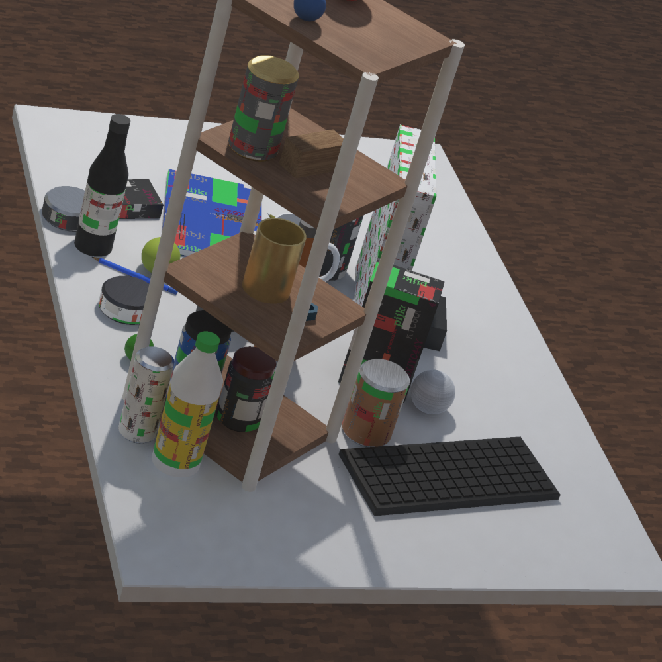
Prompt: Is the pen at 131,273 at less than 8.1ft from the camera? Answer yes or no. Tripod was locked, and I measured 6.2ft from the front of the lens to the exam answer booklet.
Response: No.

